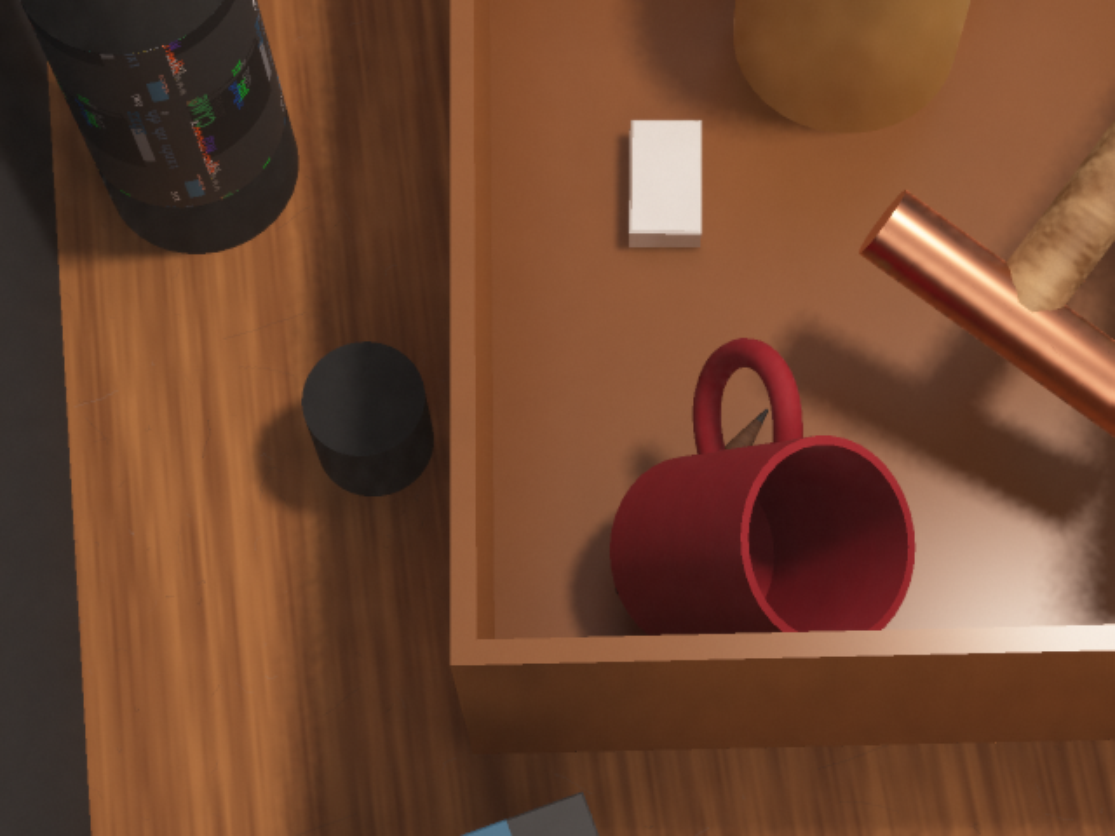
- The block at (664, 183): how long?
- ~2 inches
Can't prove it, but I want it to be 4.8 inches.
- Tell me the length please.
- ~2 inches
